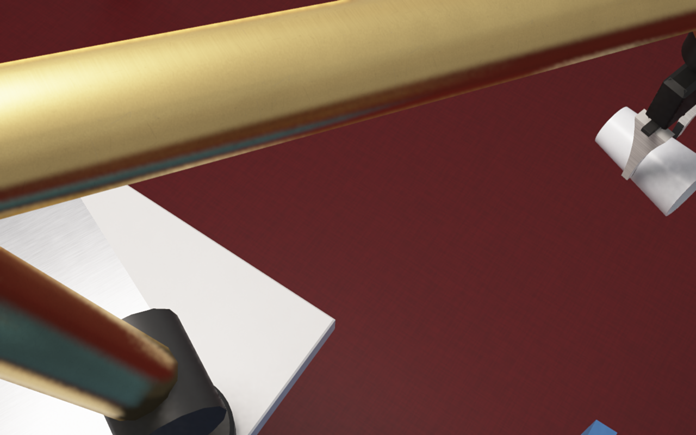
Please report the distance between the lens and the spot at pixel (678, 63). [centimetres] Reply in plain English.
About 216 centimetres from the camera.
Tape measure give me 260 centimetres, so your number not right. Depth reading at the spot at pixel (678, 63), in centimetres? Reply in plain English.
No need to estimate: it's 260 centimetres.
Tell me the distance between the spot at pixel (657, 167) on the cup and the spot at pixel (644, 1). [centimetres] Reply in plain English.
Straight line: 43.3 centimetres.
